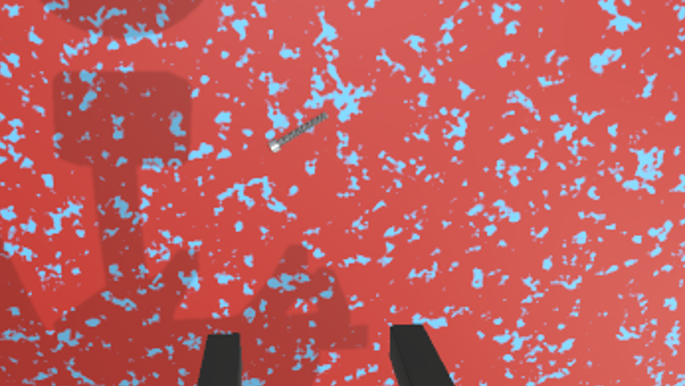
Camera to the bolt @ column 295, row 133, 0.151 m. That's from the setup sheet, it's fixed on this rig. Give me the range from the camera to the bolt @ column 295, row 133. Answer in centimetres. 15.1 centimetres
